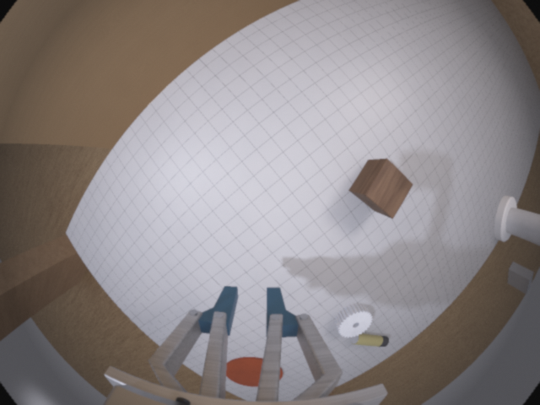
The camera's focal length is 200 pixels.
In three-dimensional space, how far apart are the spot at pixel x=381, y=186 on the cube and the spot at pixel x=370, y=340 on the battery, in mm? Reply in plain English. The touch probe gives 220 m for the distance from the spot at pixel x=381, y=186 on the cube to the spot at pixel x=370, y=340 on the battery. It looks closer to 221 mm, so I'd double-check that 220 m.
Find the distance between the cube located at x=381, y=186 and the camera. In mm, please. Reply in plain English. That's 156 mm.
